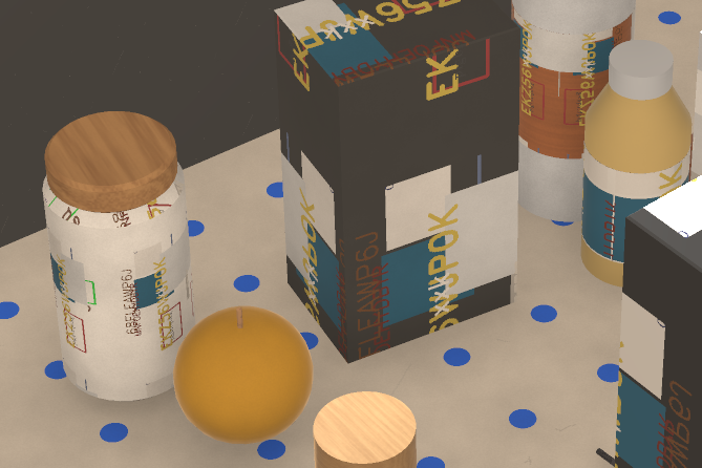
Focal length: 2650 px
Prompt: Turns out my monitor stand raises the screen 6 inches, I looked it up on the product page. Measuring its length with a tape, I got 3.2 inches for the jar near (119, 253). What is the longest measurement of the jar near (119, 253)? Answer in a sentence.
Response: It's 3.2 inches, as stated.

